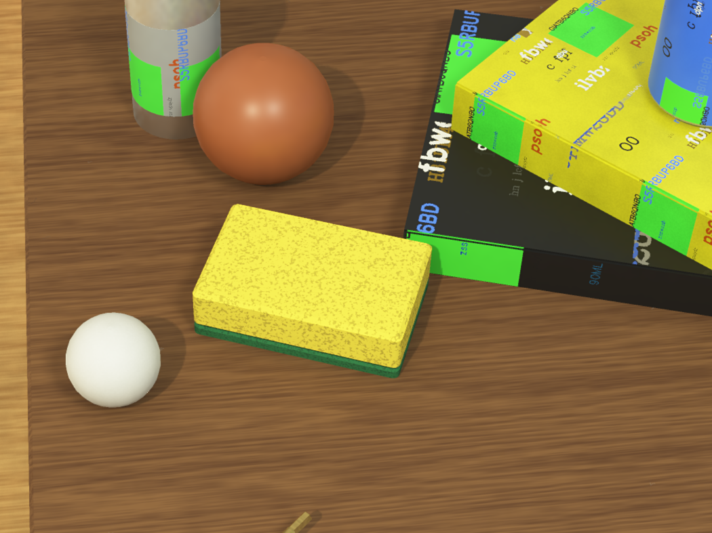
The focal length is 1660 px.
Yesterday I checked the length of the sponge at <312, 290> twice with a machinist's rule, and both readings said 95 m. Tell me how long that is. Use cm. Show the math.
95 m can't be right, so I'll go by the picture.
Depth ≈ 71.9 cm
Edges: (205, 264), (419, 313)
Size in the image = √((419 − 205)² + (313 − 264)²) = 220 px
Actual size = depth × size in the image ÷ focal length = 71.9 × 220 ÷ 1660 = 9.5 cm
